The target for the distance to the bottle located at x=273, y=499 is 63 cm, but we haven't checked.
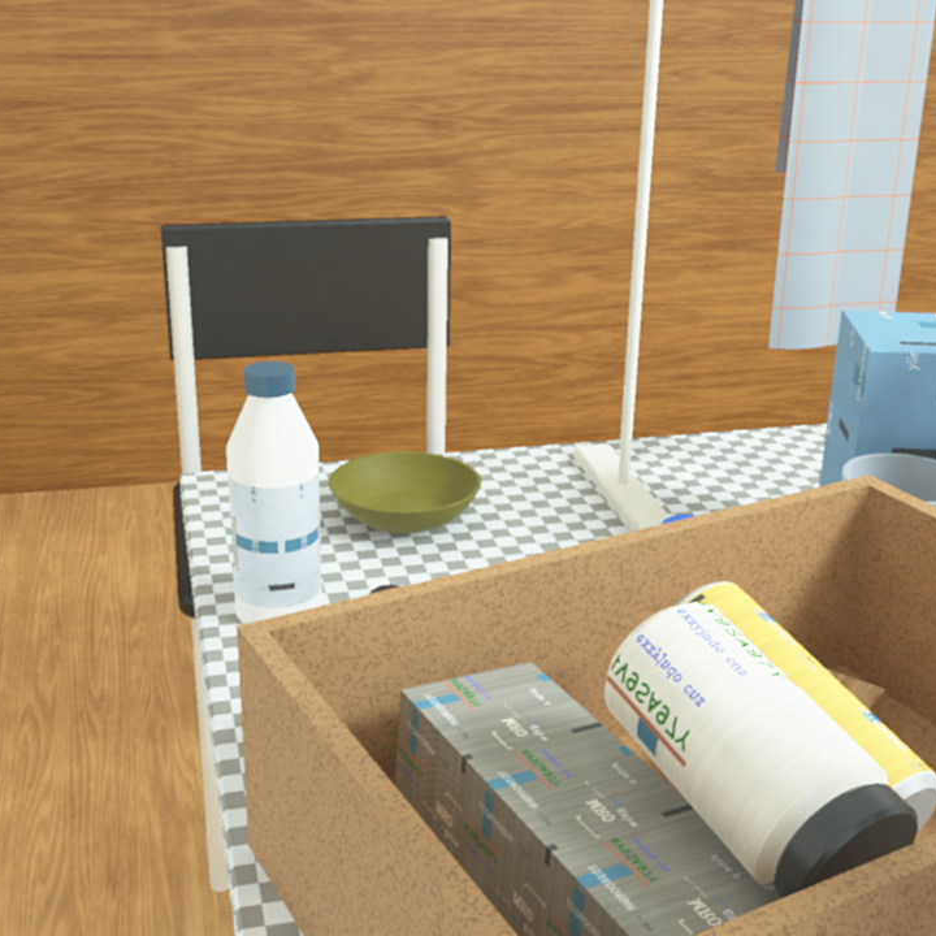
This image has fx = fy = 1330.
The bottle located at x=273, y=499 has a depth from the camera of 79 cm.
